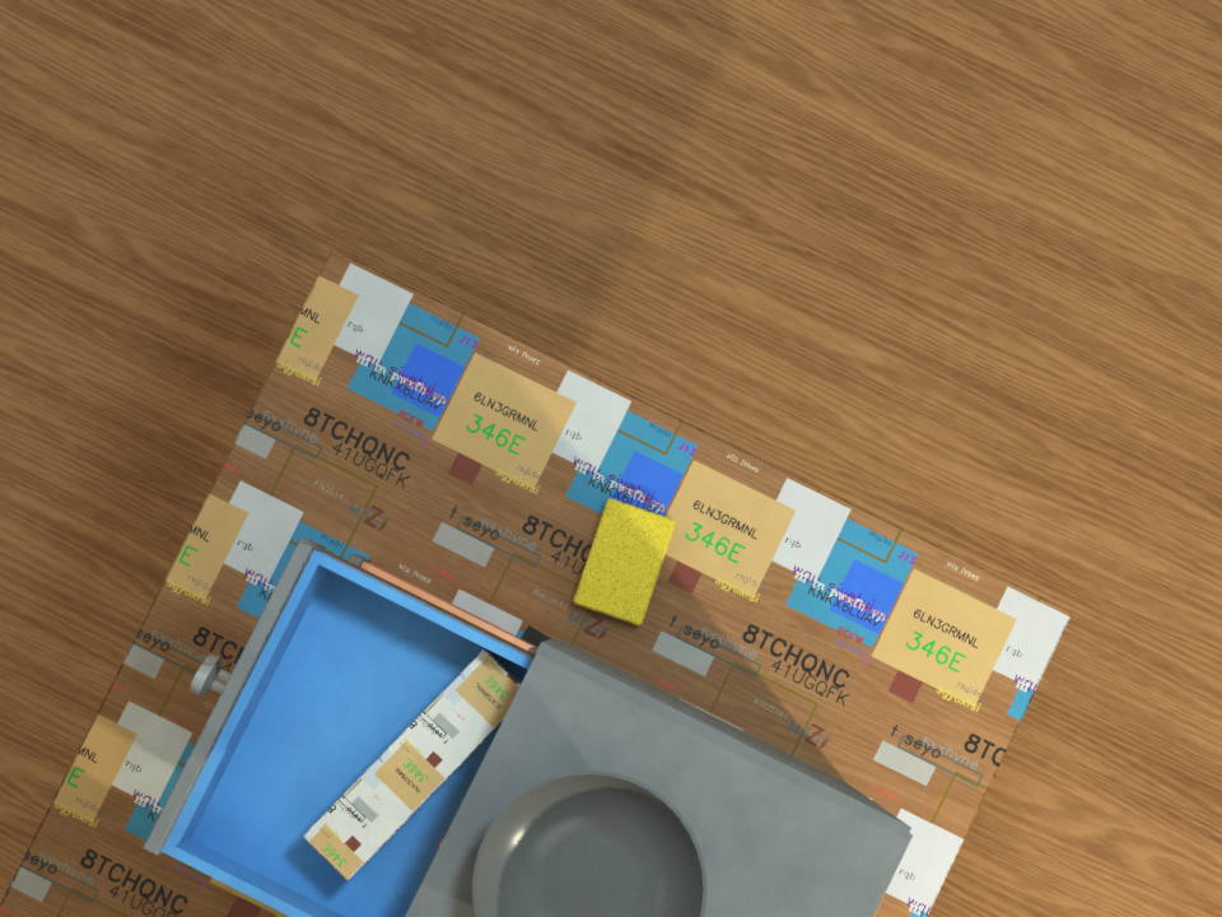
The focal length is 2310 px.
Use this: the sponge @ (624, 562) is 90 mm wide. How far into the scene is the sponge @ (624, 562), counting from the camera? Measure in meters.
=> The depth is 2.91 m.
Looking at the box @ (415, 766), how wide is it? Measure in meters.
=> 0.06 m
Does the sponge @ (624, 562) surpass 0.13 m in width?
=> no
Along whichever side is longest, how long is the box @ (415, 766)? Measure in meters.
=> 0.27 m end to end.
